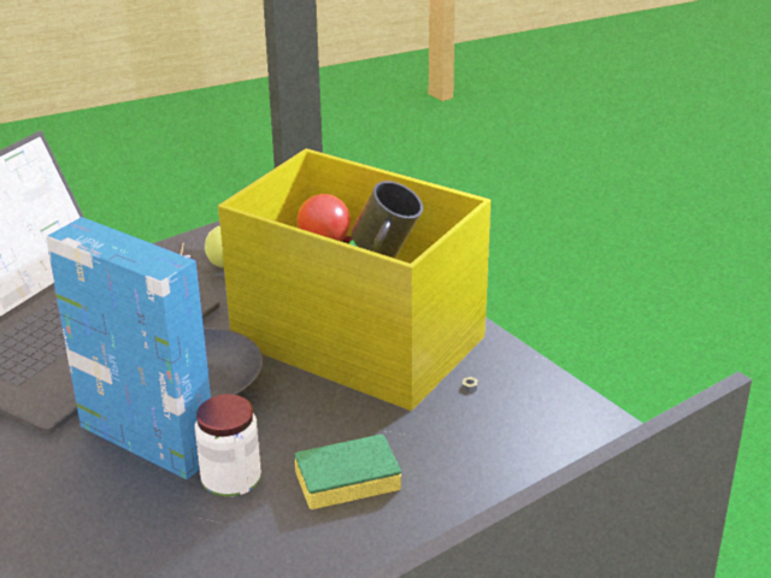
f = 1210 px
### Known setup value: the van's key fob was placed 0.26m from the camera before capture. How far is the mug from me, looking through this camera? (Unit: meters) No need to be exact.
1.5m

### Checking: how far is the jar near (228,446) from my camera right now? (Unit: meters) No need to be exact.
1.4m

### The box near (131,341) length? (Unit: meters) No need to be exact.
0.3m

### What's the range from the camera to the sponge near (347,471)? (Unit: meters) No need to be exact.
1.4m

